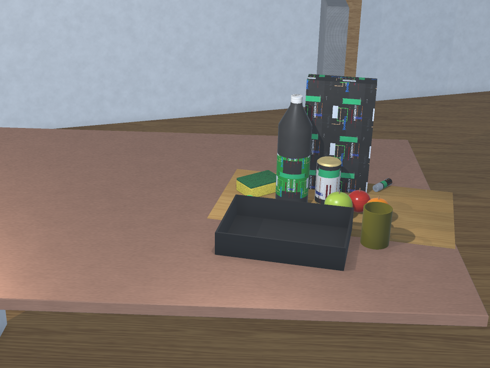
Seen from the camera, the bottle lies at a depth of 1.98m.
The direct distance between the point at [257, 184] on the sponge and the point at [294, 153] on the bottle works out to 0.19m.
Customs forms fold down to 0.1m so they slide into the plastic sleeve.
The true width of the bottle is 0.09m.
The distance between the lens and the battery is 2.18m.
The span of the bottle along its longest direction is 0.28m.
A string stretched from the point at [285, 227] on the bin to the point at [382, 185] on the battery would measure 0.38m.
